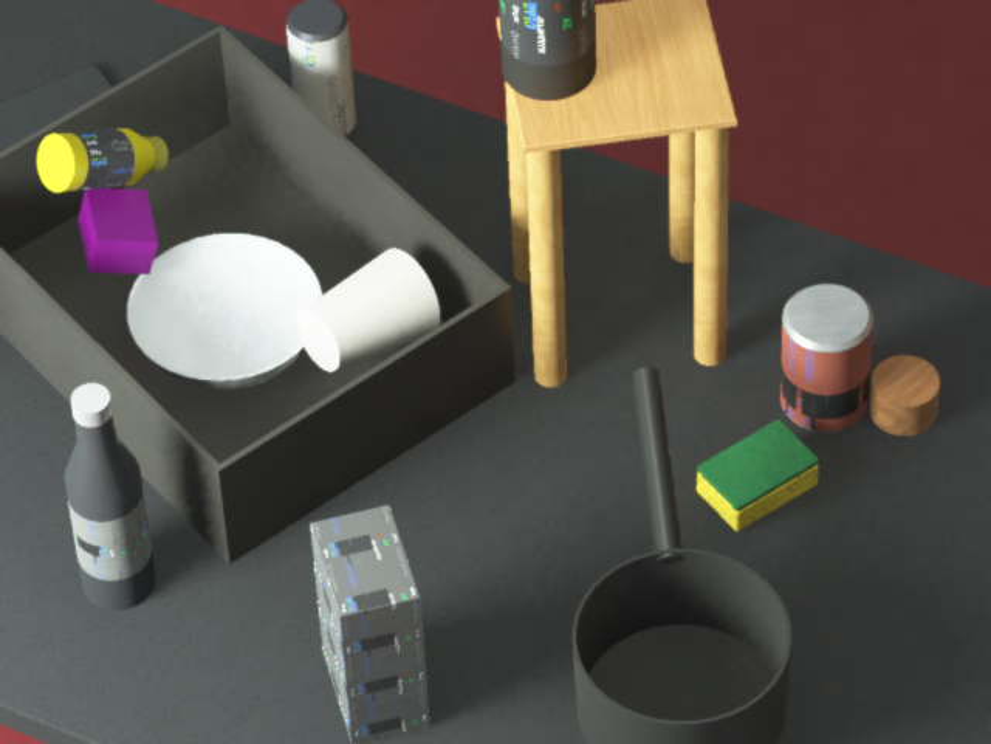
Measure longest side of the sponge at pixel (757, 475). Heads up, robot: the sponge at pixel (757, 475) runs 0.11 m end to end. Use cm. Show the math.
Real span = 11.0 cm, as given
So the length is 11.0 cm.
